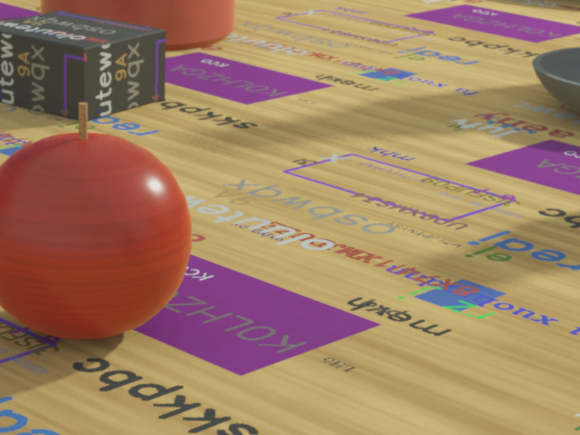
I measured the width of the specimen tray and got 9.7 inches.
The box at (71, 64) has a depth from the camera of 28.1 inches.
